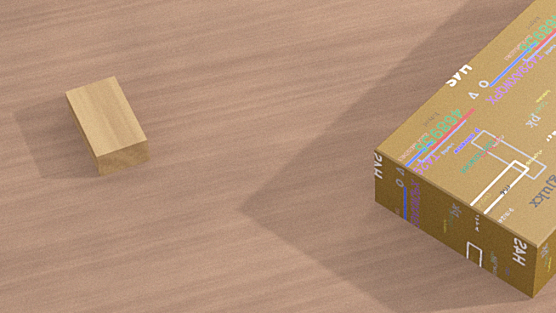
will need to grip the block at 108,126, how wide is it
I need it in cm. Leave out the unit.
2.7

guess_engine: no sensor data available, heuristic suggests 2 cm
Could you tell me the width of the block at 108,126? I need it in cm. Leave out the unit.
2.7

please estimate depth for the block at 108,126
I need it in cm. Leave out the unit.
79.9

